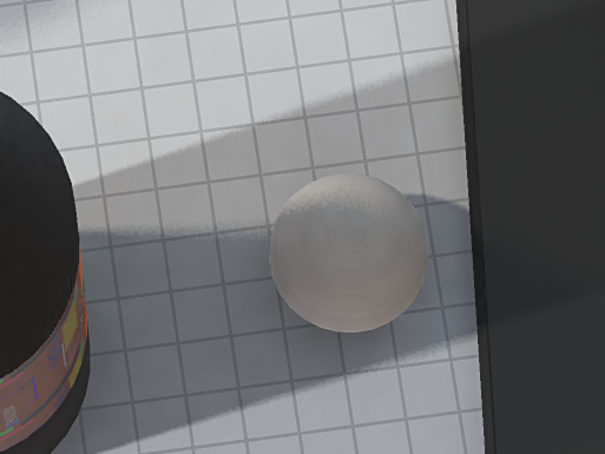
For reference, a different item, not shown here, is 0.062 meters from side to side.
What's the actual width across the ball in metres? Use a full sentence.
The width of the ball is 0.035 meters.
